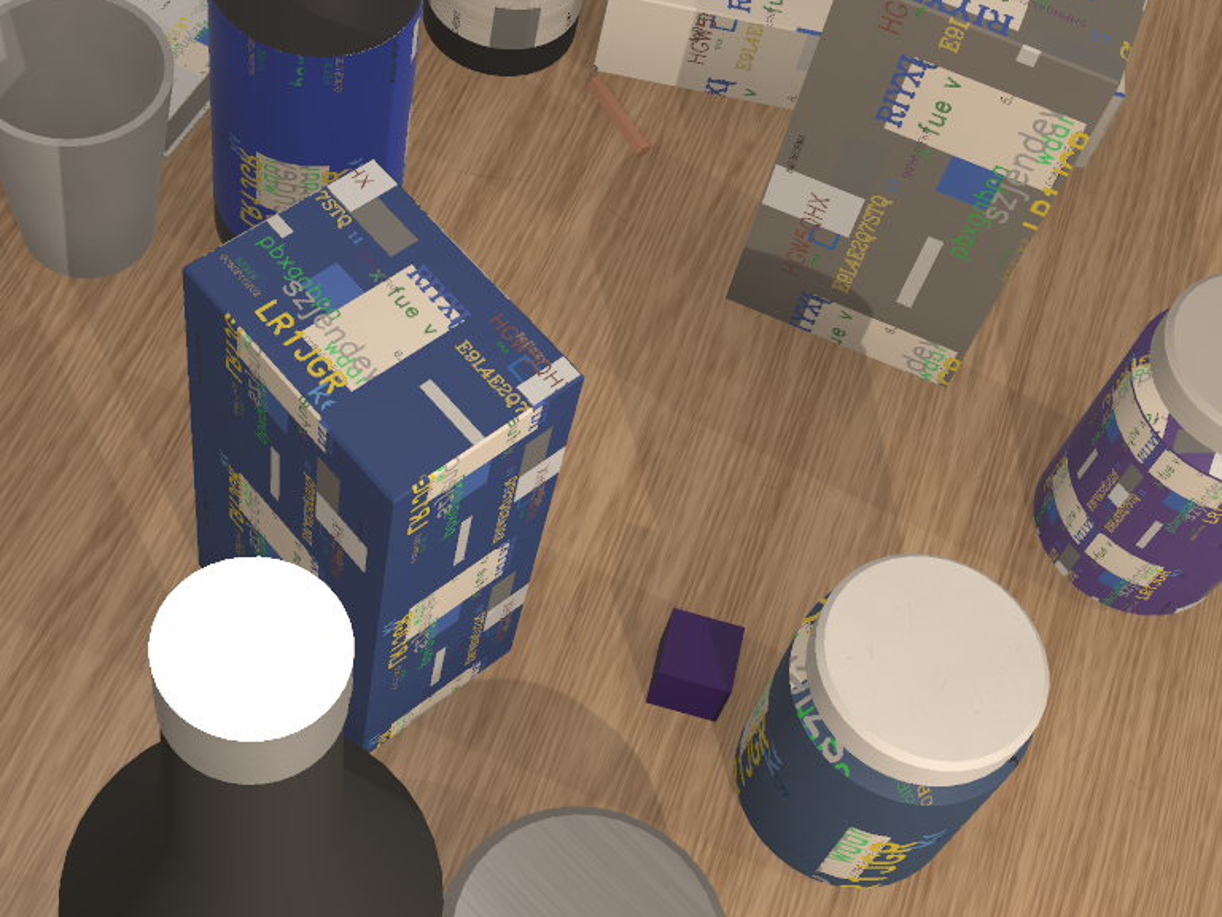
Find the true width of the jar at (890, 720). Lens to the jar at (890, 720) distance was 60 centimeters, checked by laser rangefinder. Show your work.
Depth ≈ 60.0 cm (given)
Opposite edges: (796, 635), (980, 804)
Size in pixels = √((980 − 796)² + (804 − 635)²) = 250 px
Focal length ≈ 1920 px
Actual size = depth × size in pixels / focal length = 60.0 × 250 / 1920 = 7.8 cm
